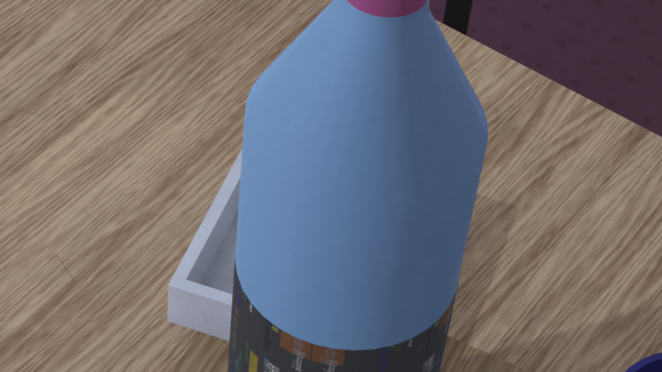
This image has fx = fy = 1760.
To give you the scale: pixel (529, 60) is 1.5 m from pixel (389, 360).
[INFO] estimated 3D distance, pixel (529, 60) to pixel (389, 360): 1.5 m
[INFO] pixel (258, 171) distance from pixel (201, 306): 0.235 m
